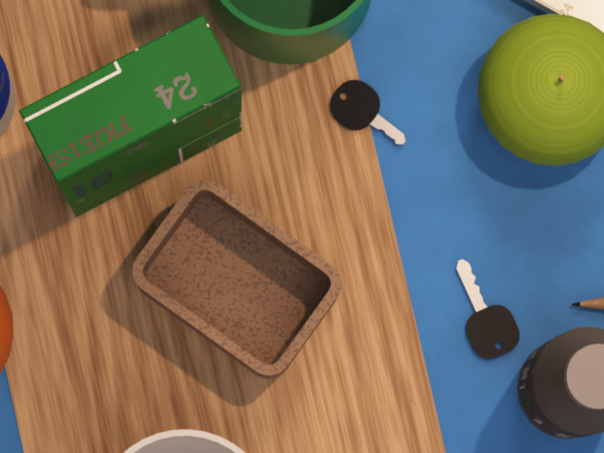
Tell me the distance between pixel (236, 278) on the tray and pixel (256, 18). 0.13 m.
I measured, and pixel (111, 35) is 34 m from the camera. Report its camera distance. I think there's been a mix-up: it looks like 1.58 m, not 34 m.
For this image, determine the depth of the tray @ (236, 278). 1.57 m.
